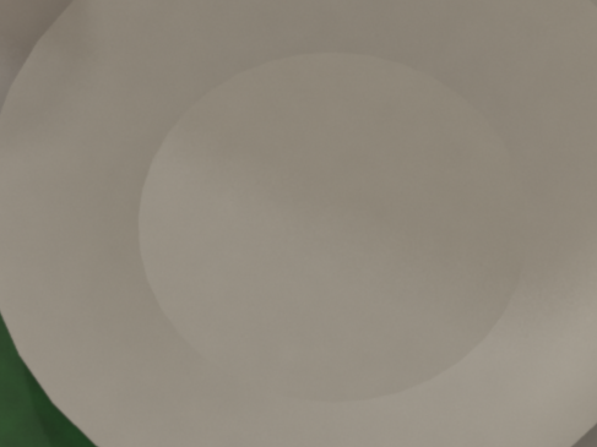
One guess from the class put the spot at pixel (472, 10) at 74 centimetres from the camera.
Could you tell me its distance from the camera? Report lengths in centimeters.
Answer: approximately 80.6 centimetres
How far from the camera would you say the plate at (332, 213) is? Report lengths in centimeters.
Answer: approximately 79.1 centimetres
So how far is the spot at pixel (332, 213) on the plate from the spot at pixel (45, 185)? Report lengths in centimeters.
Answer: approximately 6.6 centimetres
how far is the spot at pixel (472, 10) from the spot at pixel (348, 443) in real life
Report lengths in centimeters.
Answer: approximately 11.3 centimetres
